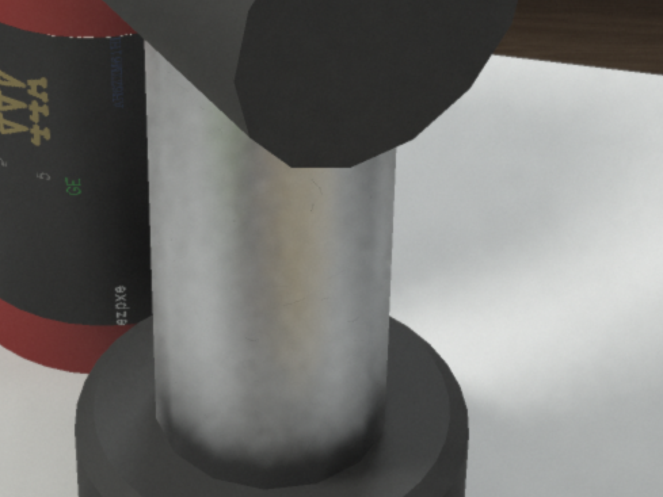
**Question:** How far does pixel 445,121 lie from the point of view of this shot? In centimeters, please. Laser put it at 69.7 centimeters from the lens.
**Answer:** 69.7

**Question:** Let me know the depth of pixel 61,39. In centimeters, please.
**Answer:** 56.6

